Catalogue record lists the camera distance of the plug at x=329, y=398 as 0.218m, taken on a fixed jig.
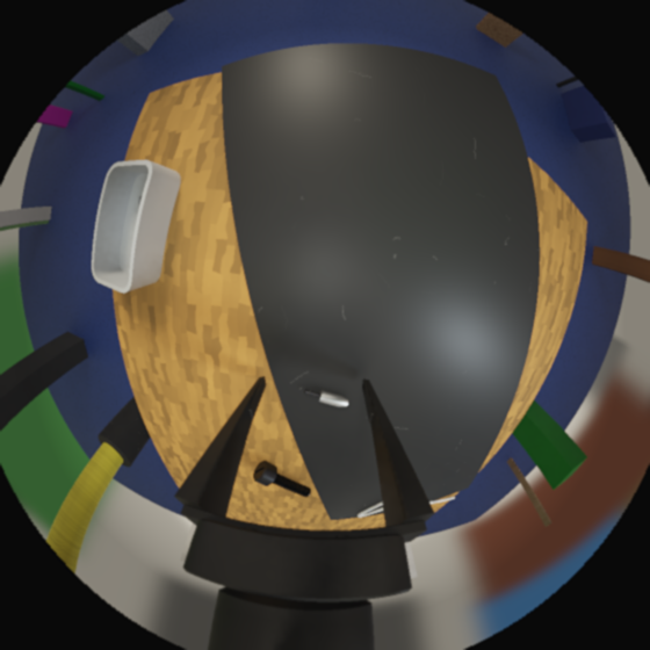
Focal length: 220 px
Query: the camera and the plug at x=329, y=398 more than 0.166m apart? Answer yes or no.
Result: yes
